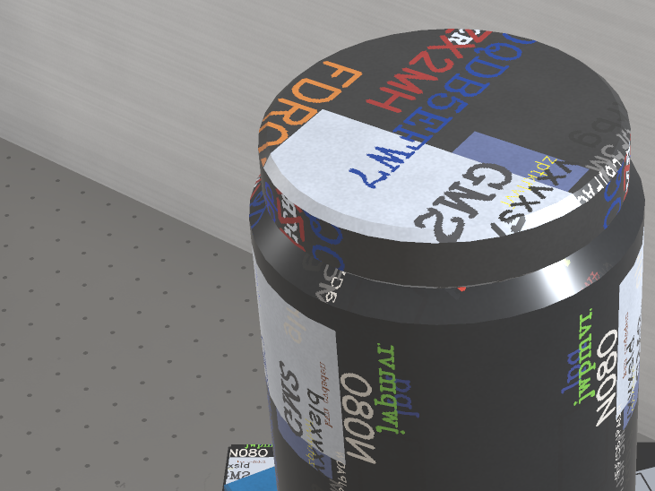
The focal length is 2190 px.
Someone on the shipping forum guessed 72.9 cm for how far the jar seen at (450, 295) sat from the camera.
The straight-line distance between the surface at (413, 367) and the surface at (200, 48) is 37 cm.
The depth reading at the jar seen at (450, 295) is 43.8 cm.
